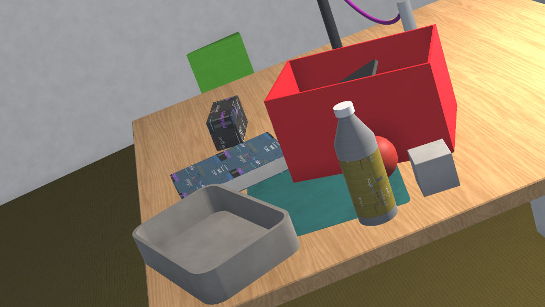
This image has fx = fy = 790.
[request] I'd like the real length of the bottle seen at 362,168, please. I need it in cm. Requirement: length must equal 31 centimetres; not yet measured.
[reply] 20.3
